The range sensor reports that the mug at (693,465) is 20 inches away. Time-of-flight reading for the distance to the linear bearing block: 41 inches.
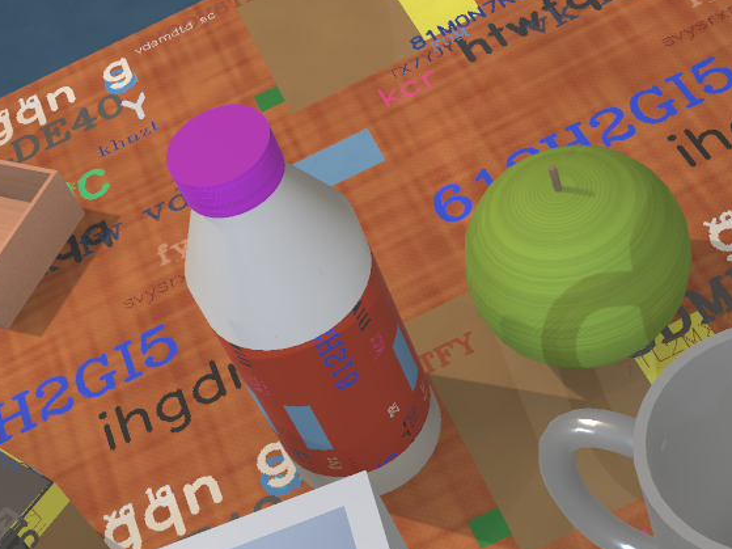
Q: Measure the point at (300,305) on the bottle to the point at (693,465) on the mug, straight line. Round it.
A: 6 inches
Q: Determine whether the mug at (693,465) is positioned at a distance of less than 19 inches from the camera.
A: no
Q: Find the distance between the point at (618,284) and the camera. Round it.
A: 23 inches
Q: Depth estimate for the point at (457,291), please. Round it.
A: 27 inches
